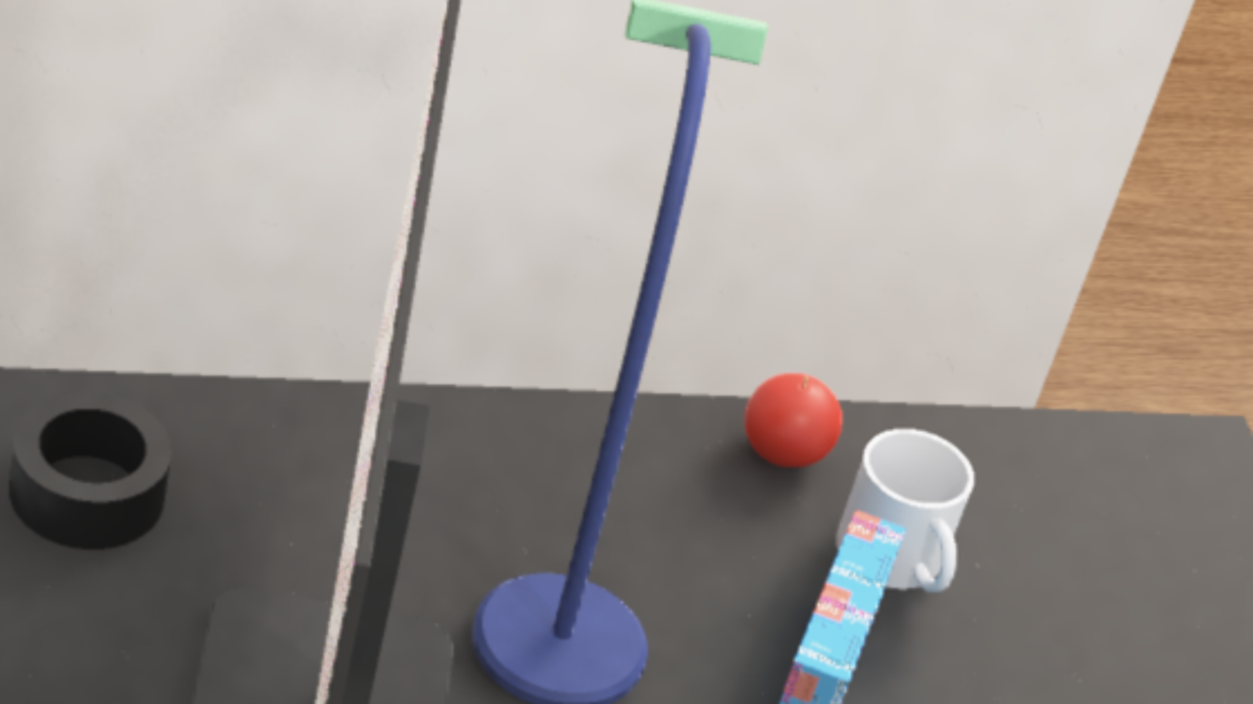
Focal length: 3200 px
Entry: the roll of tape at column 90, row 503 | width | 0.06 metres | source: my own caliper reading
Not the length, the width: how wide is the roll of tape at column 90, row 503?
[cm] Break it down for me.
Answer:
Actual size ≈ 6.0 cm (given)
There's nothing to calculate: the width is 6.0 cm.
